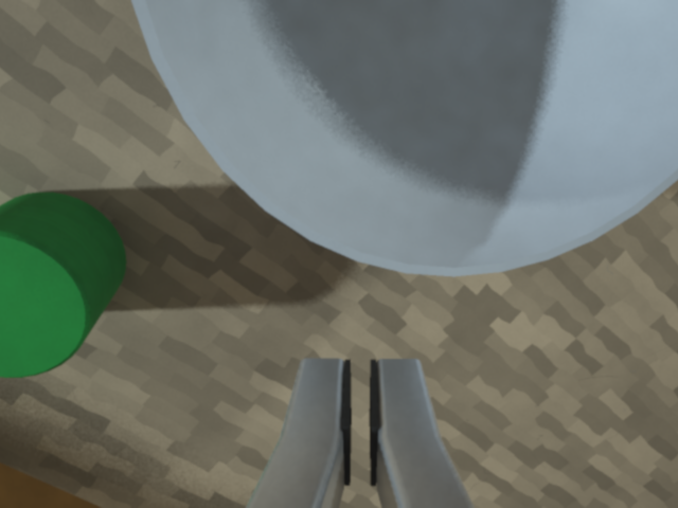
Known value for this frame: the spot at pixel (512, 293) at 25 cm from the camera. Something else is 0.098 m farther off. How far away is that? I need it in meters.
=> That comes to 0.348 m.
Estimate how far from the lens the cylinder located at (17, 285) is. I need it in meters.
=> 0.166 m from the camera.
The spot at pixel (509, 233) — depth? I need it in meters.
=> It's 0.171 m away.
